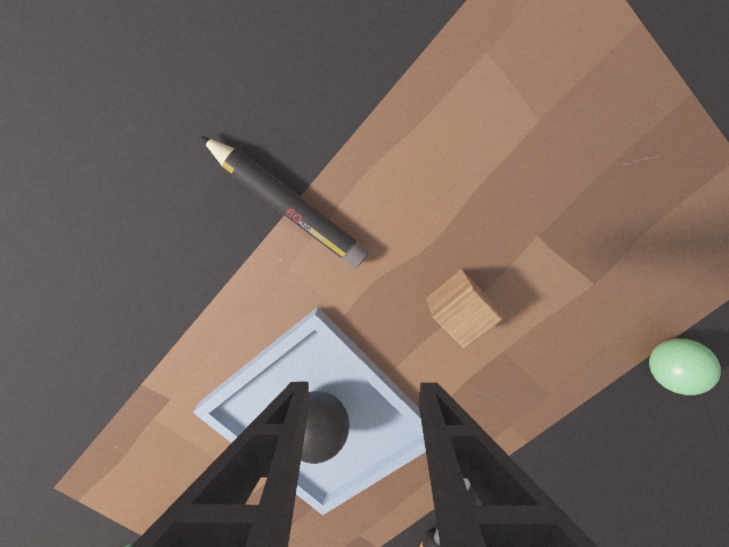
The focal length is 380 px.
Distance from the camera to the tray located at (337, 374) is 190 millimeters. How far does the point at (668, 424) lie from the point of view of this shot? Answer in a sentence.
It's 201 millimeters away.

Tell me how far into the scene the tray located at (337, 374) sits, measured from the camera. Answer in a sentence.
I'll go with the given 190 millimeters.

